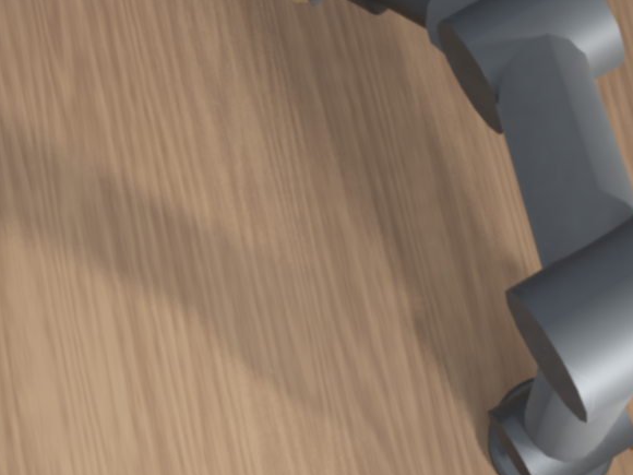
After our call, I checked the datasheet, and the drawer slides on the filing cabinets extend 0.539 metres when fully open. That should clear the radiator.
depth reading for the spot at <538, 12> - 0.939 metres.
